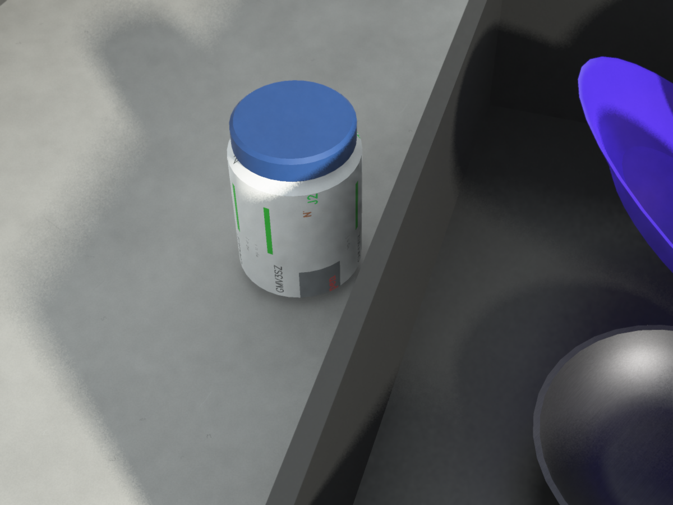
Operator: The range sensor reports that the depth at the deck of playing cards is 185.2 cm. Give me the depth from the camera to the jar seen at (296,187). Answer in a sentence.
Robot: The camera sees the jar seen at (296,187) at a depth of 49.7 cm.
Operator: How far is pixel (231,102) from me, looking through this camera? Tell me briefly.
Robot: The distance from the camera to pixel (231,102) is 67.3 cm.
